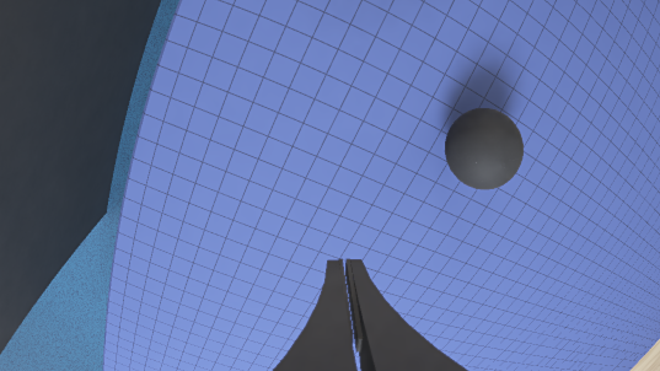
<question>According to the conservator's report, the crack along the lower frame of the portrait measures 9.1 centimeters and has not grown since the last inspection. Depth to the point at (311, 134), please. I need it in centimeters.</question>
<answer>18</answer>
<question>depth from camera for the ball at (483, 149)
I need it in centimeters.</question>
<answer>15</answer>
